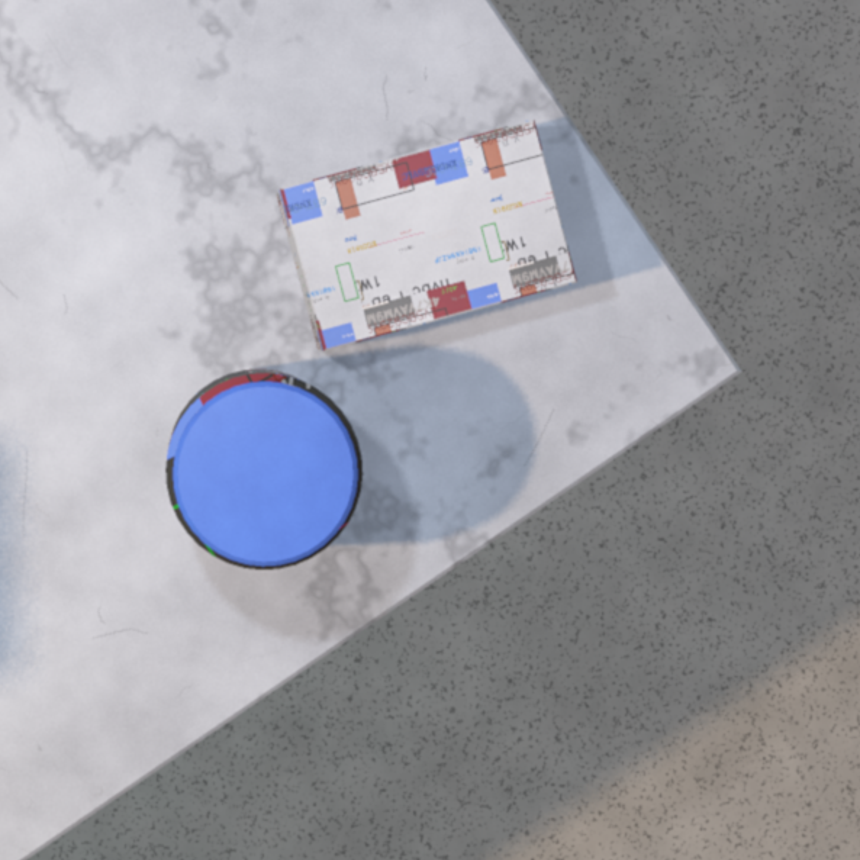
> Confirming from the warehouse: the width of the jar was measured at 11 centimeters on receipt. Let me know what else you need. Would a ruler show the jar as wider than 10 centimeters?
yes
